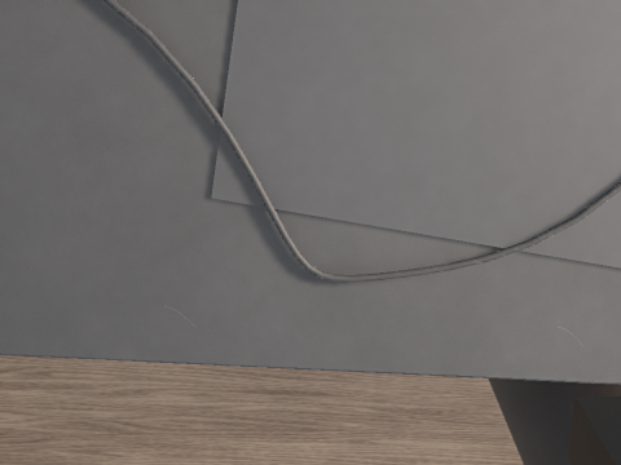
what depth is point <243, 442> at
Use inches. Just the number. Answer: 49.7
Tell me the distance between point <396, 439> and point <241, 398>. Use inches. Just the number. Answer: 11
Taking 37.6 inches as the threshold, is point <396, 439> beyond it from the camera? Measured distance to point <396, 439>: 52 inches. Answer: Yes.
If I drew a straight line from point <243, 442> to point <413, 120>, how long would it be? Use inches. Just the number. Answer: 43.3
